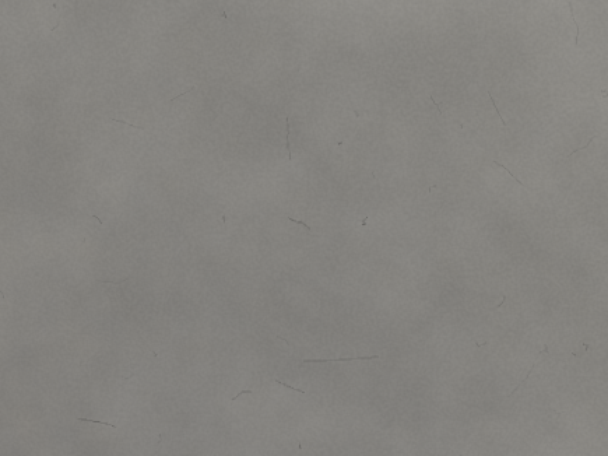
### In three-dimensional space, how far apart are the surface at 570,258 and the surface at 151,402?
121mm

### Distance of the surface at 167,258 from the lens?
614mm

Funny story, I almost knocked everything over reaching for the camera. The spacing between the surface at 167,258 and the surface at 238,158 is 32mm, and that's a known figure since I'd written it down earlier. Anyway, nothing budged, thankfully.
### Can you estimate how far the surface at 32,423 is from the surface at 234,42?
115mm

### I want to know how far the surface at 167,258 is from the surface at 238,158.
32mm

